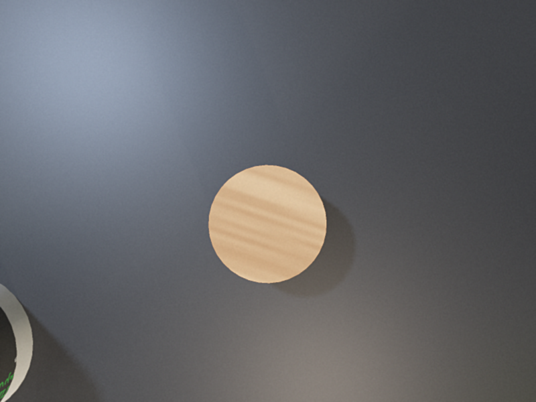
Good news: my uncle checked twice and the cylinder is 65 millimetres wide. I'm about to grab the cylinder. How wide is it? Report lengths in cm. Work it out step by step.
Physical span = 6.5 cm (your figure)
There's nothing to calculate: the width is 6.5 cm.
